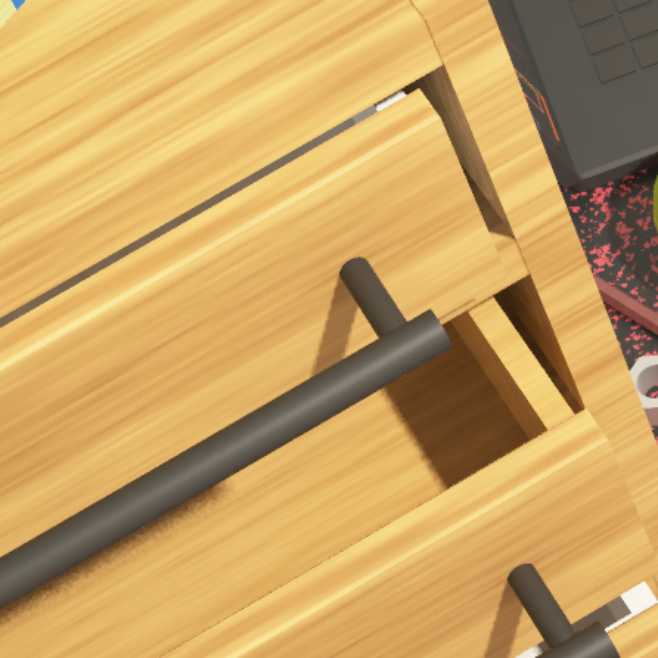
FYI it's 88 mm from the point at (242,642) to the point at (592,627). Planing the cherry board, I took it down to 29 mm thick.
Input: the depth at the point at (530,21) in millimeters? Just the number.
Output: 1205
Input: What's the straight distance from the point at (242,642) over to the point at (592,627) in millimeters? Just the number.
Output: 88
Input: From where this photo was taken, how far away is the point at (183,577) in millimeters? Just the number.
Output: 750
